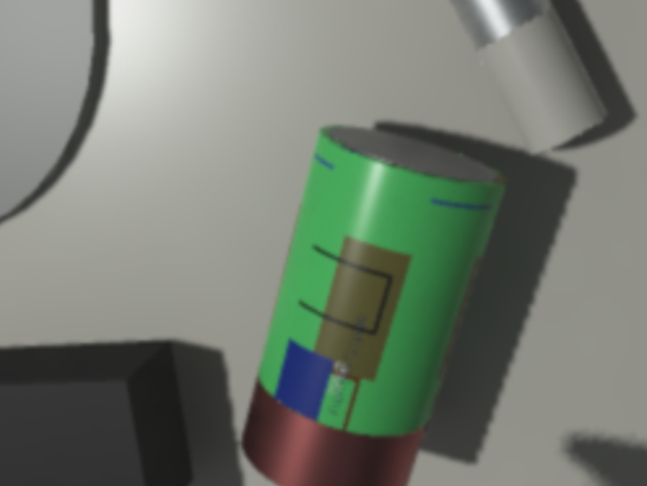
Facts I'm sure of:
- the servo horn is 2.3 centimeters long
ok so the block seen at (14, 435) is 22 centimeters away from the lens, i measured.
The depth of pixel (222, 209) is 22.5 centimeters.
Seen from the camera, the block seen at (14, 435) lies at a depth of 22 centimeters.
